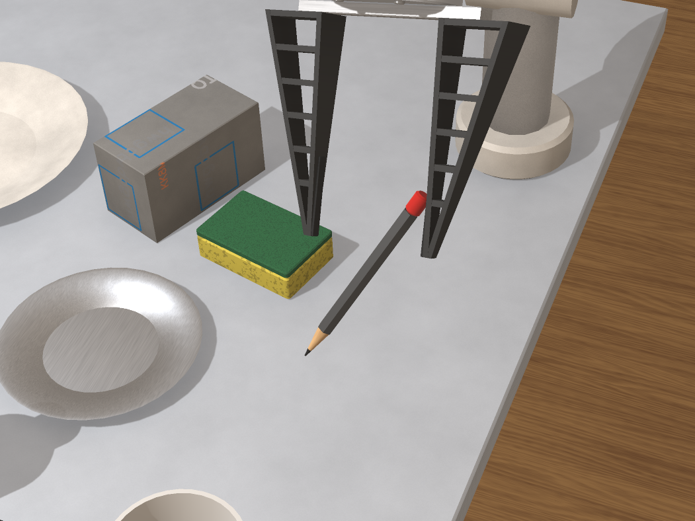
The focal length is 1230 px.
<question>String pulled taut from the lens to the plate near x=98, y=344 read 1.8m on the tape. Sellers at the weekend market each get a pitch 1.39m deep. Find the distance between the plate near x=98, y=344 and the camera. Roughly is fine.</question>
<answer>1.8m</answer>
